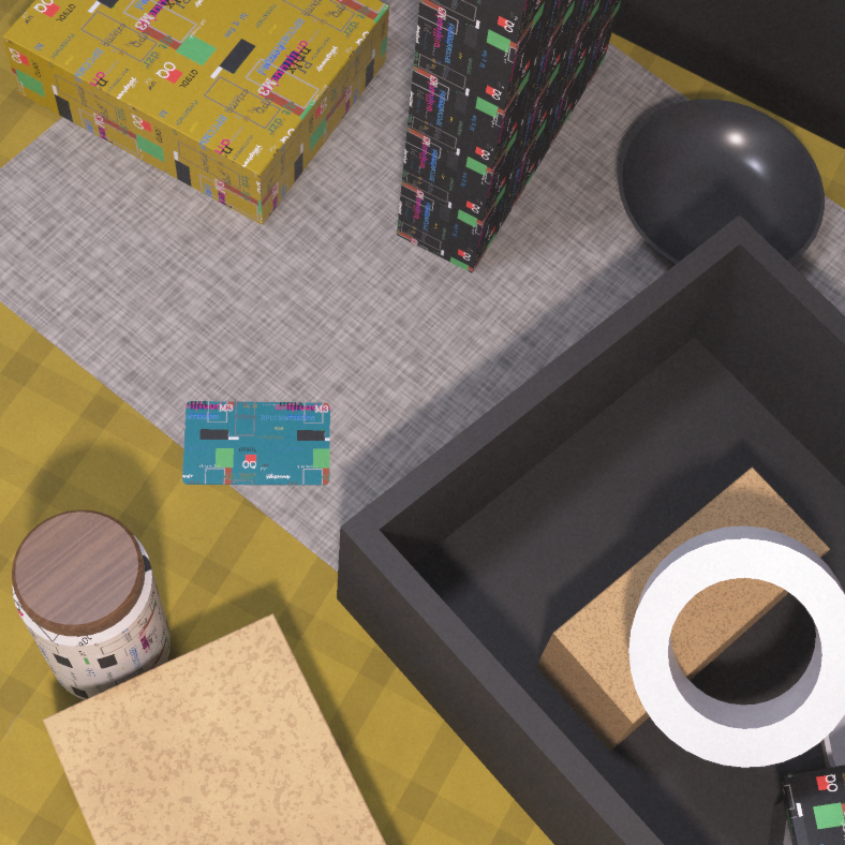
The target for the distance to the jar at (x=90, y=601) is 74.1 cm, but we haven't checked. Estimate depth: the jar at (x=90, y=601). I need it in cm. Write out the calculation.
Real size ≈ 6.5 cm
Edge pixels: (26, 627), (151, 569)
Size in pixels = √((151 - 26)² + (627 - 569)²) = 138 px
Focal length ≈ 1530 px
Depth = focal length × real size / size in pixels = 1530 × 6.5 / 138 = 72.1 cm
